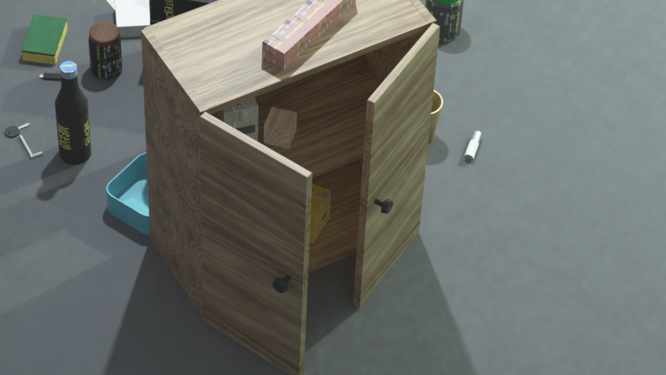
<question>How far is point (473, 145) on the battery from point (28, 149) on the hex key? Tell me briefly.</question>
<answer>About 0.84 m apart.</answer>
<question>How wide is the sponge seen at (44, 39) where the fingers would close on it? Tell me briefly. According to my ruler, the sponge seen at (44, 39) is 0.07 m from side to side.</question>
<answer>You said it's 0.07 m.</answer>
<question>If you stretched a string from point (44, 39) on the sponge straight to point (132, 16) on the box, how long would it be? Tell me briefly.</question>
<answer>I get 0.17 m.</answer>
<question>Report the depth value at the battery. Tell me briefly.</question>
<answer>The depth is 3.87 m.</answer>
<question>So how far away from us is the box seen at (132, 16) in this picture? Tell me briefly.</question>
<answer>4.04 m from the camera.</answer>
